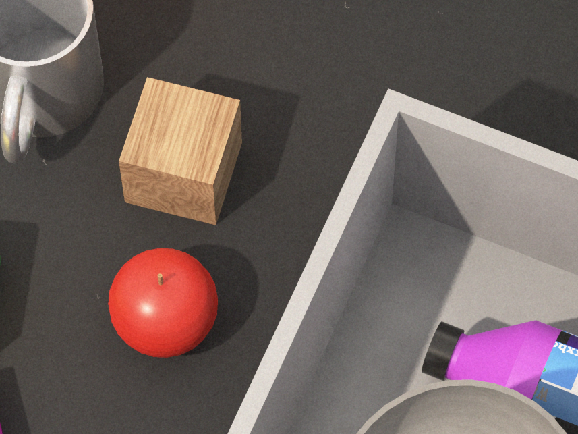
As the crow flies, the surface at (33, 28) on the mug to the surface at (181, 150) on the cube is 15 cm.
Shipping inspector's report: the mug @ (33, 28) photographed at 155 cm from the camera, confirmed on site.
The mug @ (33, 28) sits 155 cm from the camera.
